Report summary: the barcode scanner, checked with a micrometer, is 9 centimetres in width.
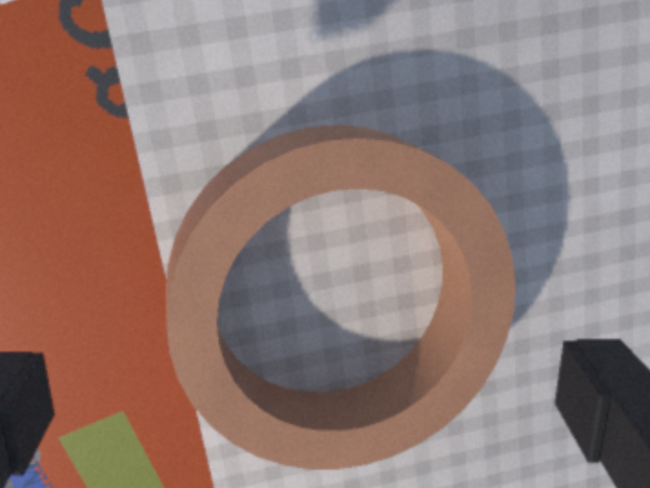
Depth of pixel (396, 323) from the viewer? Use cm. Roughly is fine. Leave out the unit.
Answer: 24
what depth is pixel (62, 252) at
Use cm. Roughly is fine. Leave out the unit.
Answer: 21
